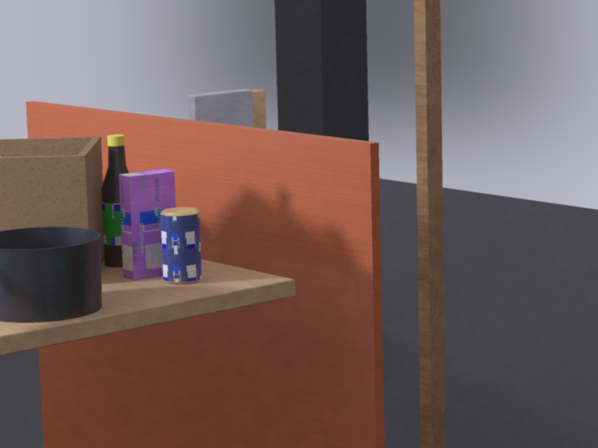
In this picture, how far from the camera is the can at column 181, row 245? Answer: The can at column 181, row 245 sits about 301 cm away.
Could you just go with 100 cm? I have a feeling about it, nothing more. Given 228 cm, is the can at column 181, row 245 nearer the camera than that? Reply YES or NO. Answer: NO
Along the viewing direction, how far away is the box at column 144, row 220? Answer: It's about 307 cm away.
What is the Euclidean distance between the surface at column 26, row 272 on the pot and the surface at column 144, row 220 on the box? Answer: Estimated: 36 cm.
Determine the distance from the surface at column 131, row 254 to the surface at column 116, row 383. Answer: About 82 cm.
